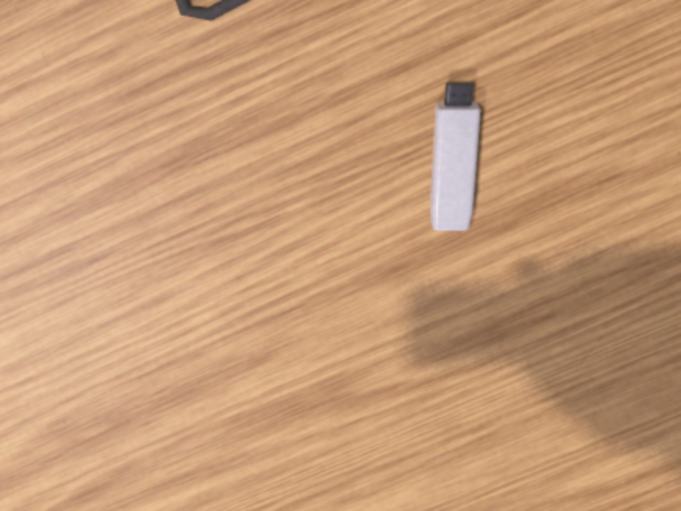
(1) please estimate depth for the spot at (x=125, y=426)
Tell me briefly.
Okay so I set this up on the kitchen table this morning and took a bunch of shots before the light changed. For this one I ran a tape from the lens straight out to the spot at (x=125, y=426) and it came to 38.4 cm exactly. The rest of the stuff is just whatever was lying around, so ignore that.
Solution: Relative to the camera, the spot at (x=125, y=426) sits at a depth of 38.4 cm.
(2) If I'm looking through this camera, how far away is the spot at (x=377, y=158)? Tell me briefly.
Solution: The z-distance from the camera to the spot at (x=377, y=158) is 34.3 cm.
